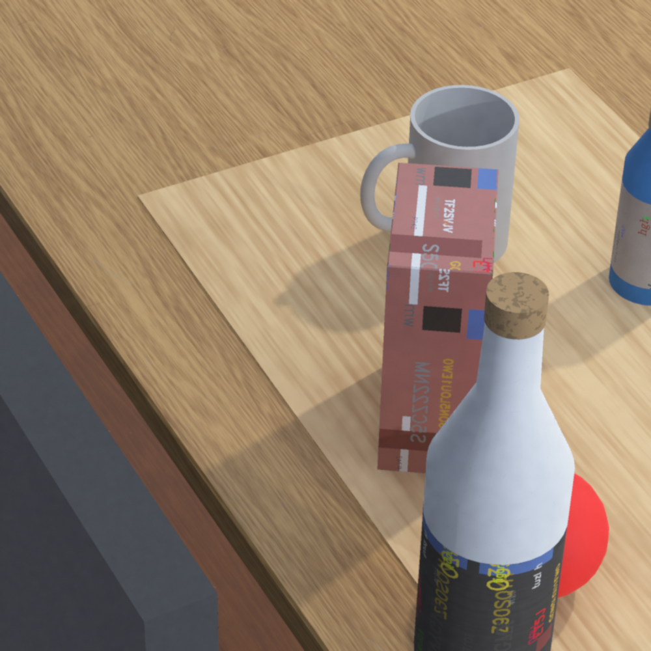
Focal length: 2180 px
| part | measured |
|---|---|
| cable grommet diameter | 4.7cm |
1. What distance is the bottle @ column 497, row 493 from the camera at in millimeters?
1089 mm.
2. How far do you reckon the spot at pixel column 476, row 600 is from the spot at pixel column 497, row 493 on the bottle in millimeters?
76 mm.
